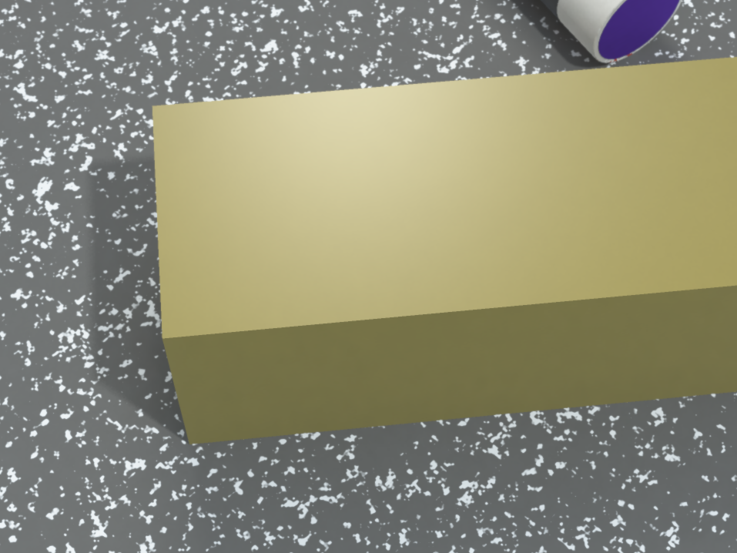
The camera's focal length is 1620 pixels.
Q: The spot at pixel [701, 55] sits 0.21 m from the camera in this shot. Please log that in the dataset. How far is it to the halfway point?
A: 0.105 m.
